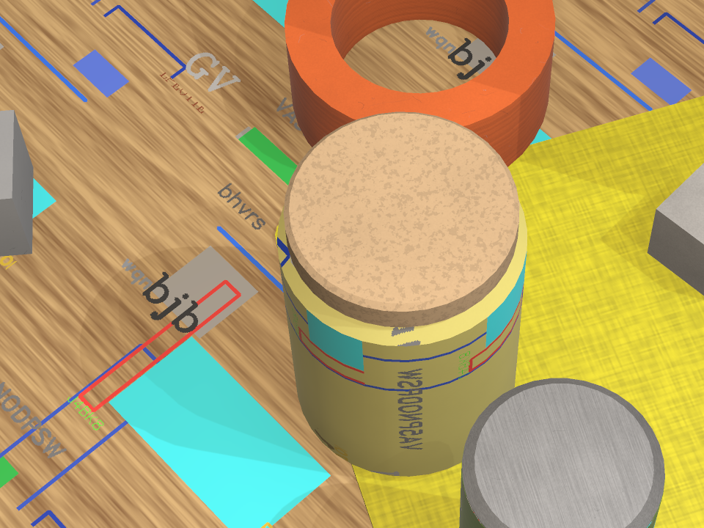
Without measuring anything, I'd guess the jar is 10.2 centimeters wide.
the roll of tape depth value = 76 centimeters
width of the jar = 8.4 centimeters
